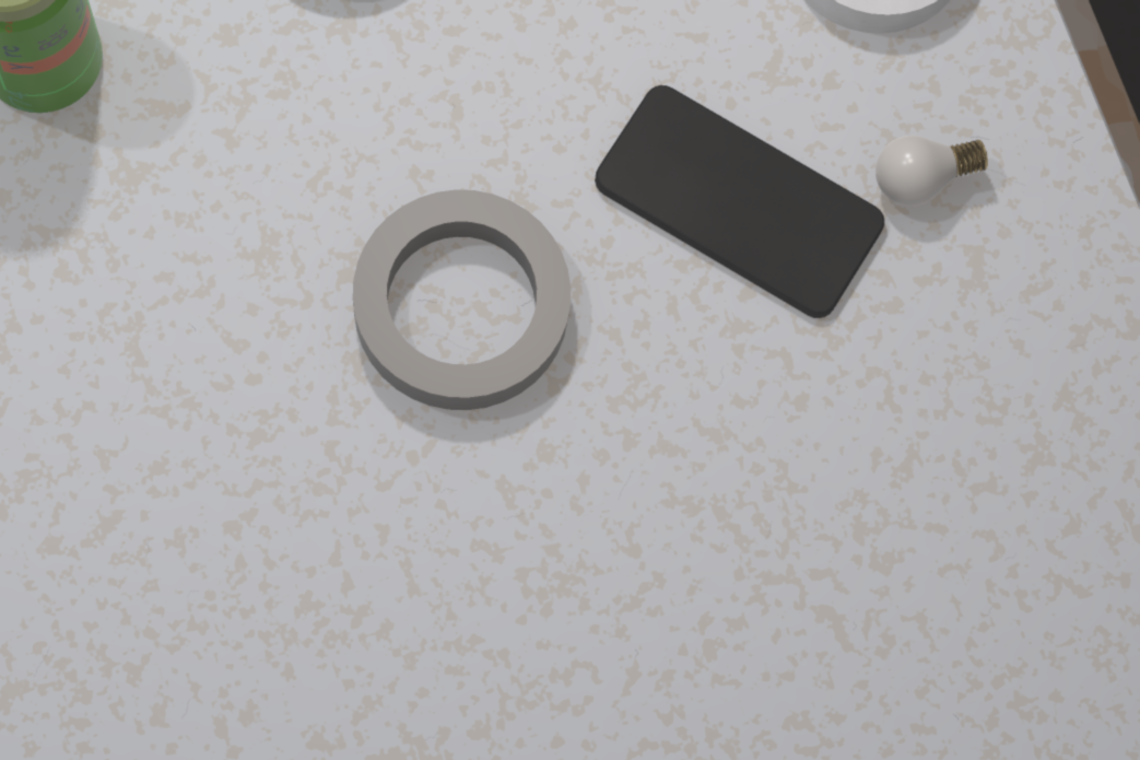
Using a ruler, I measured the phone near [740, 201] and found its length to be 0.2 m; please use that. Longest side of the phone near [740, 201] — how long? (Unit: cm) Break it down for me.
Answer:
Physical size = 20.0 cm, as given
No estimate is needed, so the answer is 20.0 cm.
